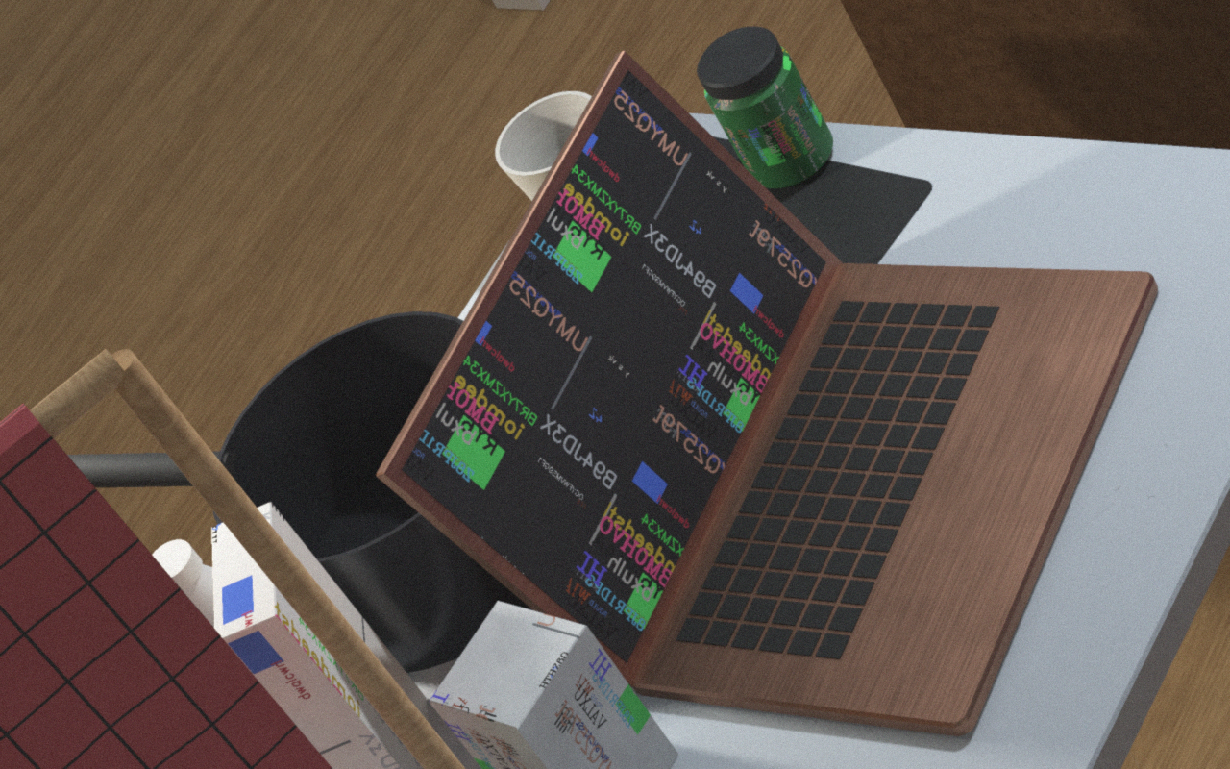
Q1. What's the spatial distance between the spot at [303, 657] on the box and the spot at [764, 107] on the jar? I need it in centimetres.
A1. 51 centimeters.

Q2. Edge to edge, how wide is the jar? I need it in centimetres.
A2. 6 centimeters.

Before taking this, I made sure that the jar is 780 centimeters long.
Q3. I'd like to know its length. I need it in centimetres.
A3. I think there's been a mix-up: it looks like 11 centimeters, not 780 centimeters.

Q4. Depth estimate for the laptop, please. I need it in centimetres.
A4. 185 centimeters.

